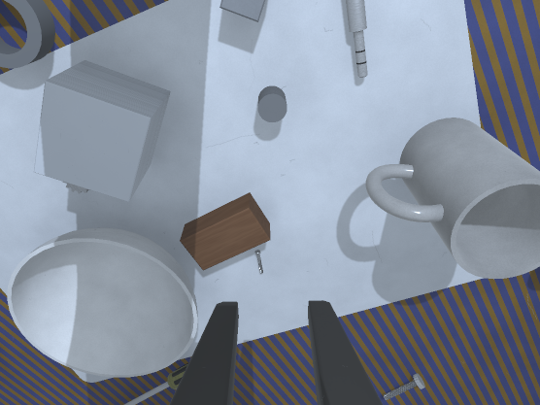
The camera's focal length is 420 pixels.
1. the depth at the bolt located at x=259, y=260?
Approximately 356 millimetres.
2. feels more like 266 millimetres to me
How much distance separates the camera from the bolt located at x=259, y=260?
Approximately 356 millimetres.
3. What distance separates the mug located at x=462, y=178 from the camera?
Approximately 237 millimetres.
